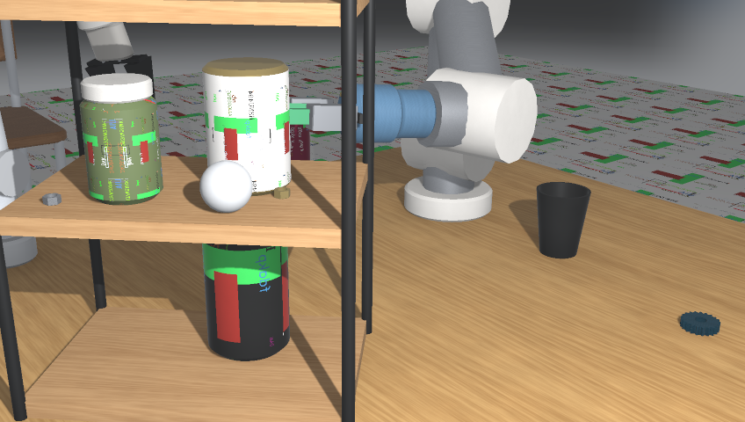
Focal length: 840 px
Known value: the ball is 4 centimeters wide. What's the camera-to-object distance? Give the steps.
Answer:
Actual size = 4.0 cm (from the question)
Edge pixels: (207, 168), (245, 205)
Apparent size = √((245 - 207)² + (205 - 168)²) = 53 px
Distance = focal length · actual size / apparent size = 840 · 4.0 / 53 = 63.4 cm
